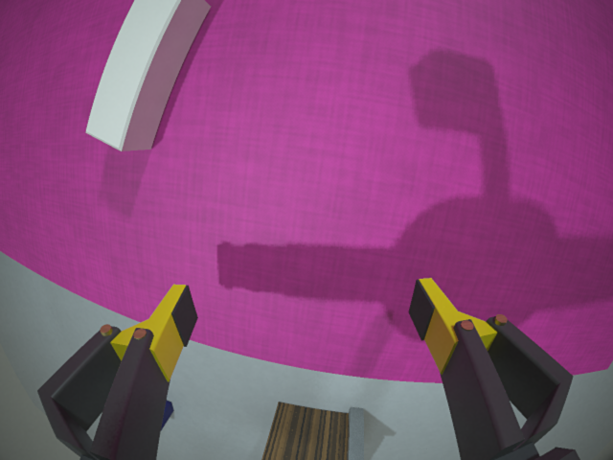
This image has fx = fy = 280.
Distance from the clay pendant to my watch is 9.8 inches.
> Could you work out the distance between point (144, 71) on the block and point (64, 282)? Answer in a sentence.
I'd say 7.1 inches.
